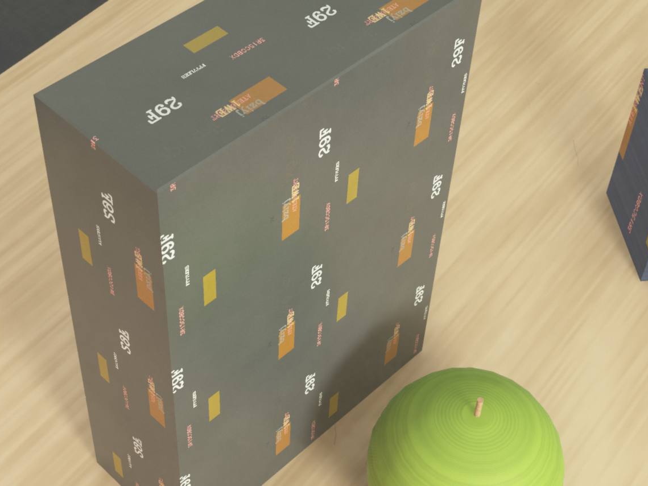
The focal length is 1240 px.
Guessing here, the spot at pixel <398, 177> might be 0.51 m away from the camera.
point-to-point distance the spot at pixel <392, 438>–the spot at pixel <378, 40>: 0.17 m
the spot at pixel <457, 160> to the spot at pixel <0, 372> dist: 0.28 m
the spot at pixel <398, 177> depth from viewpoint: 0.48 m
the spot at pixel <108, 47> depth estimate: 0.75 m
